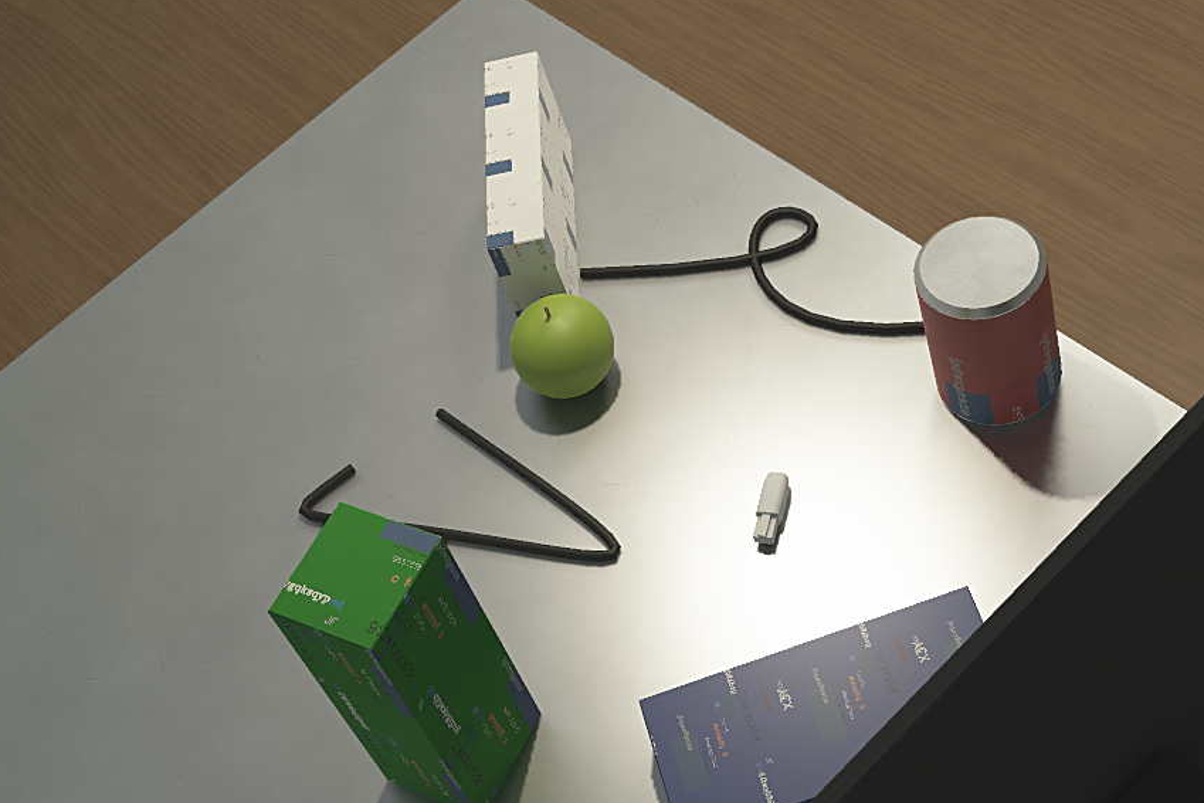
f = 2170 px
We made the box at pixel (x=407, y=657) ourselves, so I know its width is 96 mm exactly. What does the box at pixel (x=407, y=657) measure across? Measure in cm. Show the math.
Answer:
Real size ≈ 9.6 cm (given)
Answer: 9.6 cm
